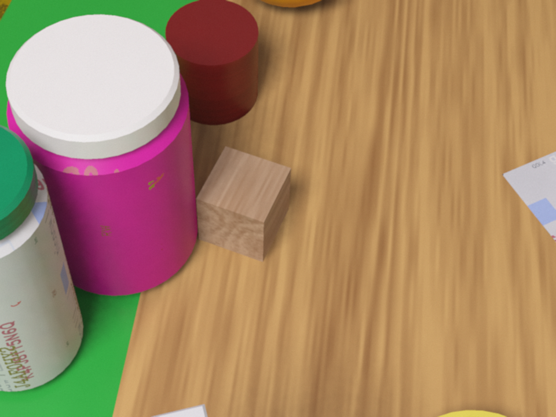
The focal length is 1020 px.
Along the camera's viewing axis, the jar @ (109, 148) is 41.5 cm out.
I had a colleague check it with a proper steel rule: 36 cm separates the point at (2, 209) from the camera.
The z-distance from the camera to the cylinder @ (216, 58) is 51.5 cm.
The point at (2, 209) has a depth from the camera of 36 cm.
